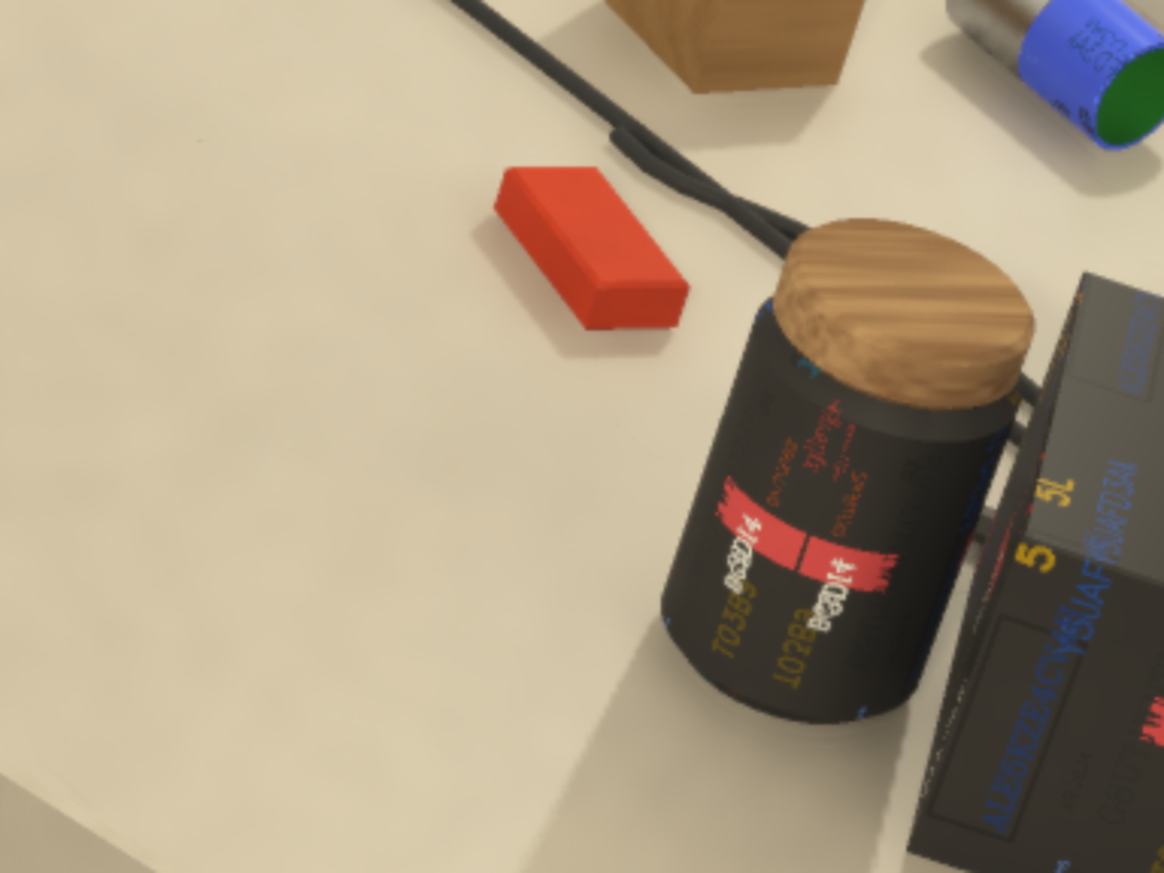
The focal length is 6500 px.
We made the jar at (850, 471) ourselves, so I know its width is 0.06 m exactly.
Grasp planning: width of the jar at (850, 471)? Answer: 0.06 m
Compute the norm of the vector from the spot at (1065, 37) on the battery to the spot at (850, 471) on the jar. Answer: Approx. 0.34 m
